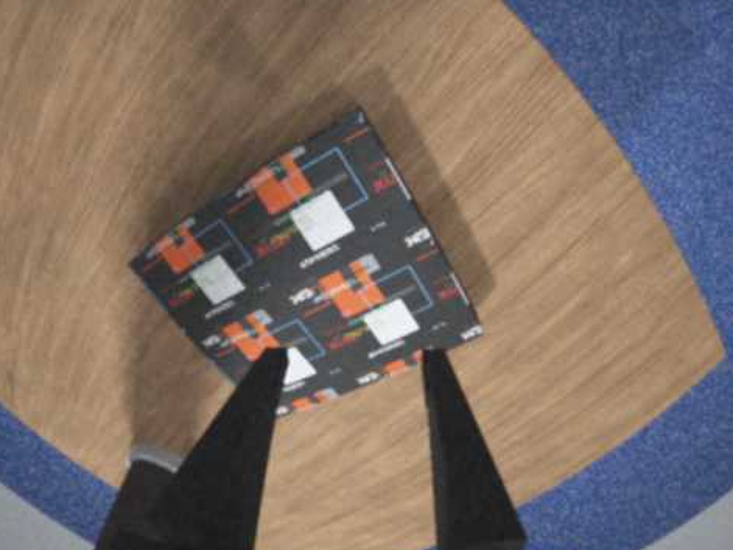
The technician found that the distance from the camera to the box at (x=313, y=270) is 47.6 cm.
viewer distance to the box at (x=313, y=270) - 47.6 cm
